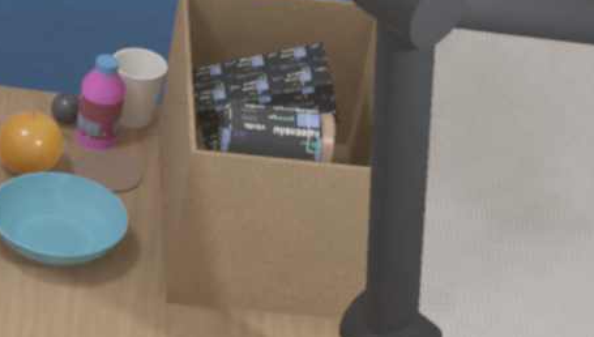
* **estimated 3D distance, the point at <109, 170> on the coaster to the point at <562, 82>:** 6 feet
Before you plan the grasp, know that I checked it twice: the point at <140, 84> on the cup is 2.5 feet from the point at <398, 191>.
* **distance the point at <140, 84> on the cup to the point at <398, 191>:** 2.5 feet
